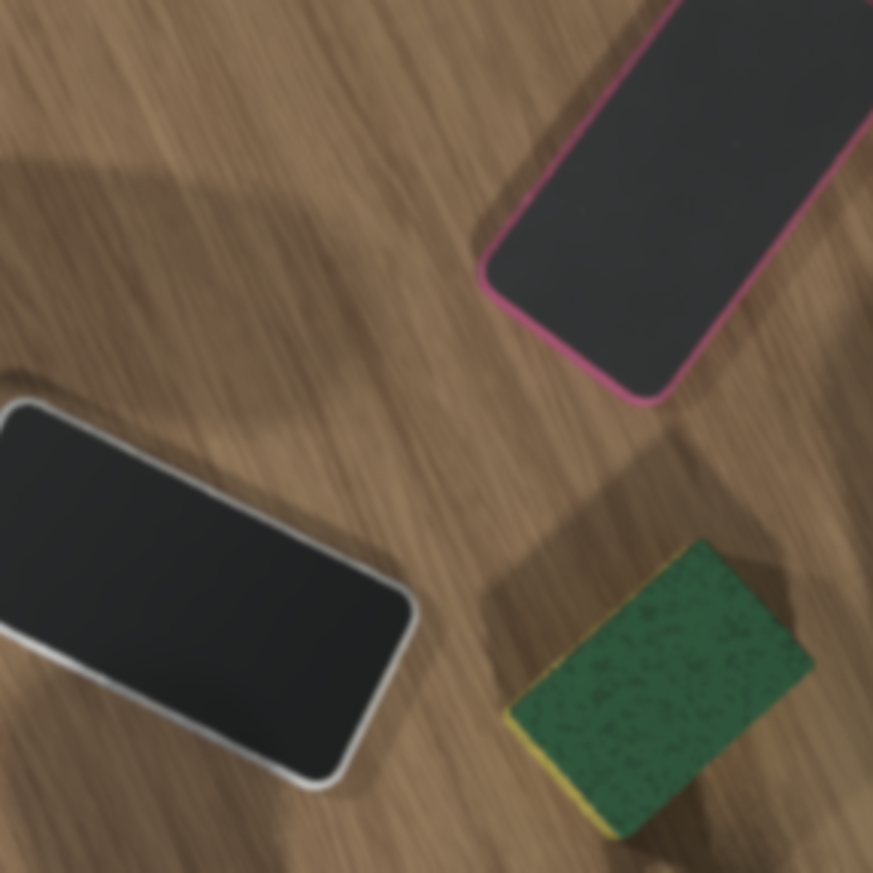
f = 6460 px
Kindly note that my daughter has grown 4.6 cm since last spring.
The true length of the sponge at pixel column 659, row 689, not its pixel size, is 9 cm.
